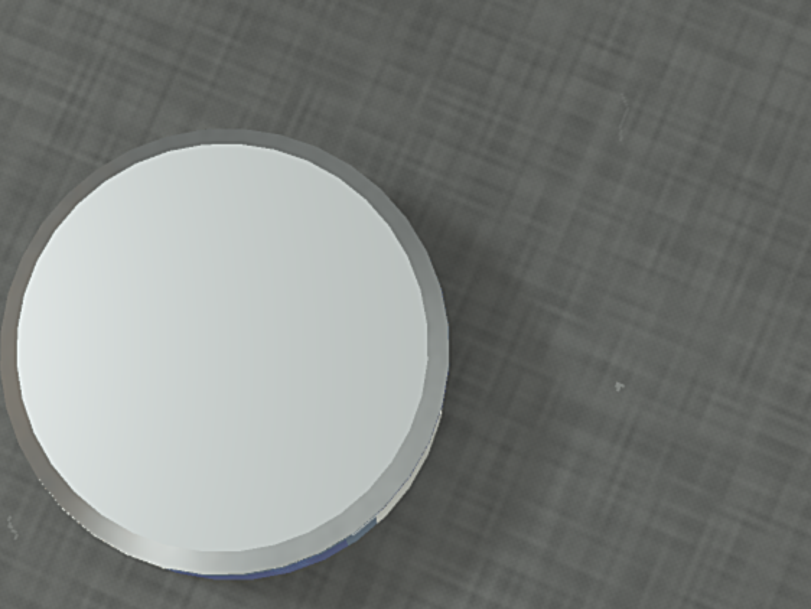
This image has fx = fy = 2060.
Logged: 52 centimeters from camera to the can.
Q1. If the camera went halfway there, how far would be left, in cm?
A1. 26

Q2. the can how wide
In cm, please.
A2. 11.4

